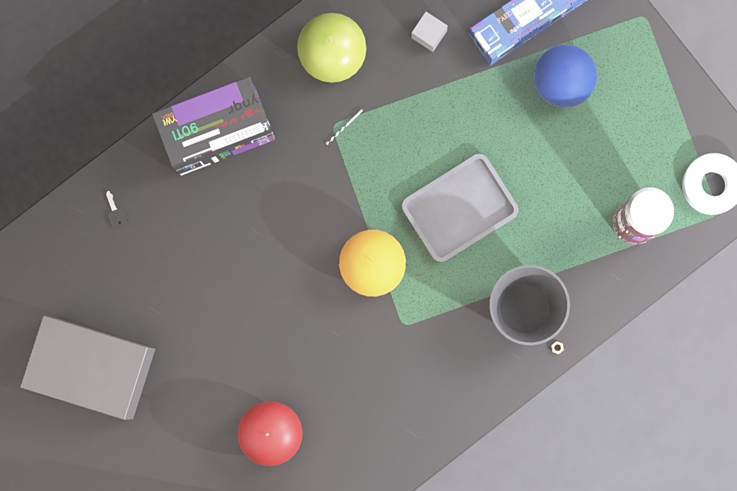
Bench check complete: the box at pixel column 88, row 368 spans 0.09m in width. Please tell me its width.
0.09m
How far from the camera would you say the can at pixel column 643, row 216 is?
1.96m
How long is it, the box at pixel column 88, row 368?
0.14m
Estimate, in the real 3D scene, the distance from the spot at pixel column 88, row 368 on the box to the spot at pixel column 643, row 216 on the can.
0.68m
